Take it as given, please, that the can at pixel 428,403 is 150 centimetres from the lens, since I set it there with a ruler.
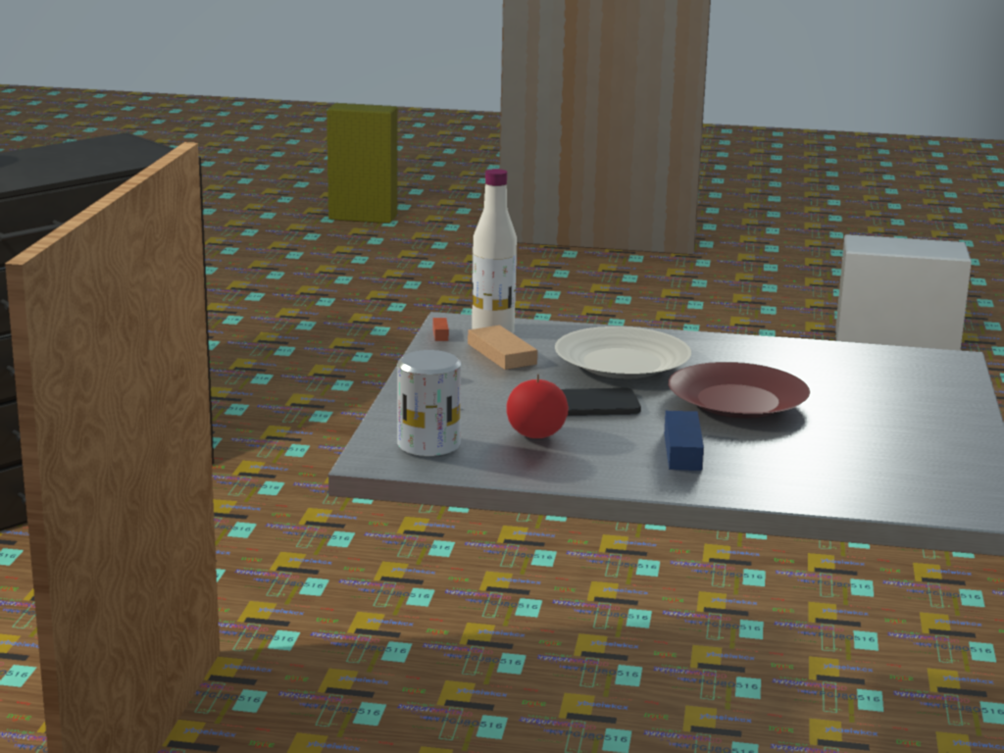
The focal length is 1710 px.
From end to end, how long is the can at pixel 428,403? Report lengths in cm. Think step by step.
Distance from the camera = 150.0 cm (given)
Edge pixels: (429, 350), (429, 457)
Size in the image = 457 − 350 = 107 px
Physical size = distance from the camera × size in the image ÷ focal length = 150.0 × 107 ÷ 1710 = 9.4 cm
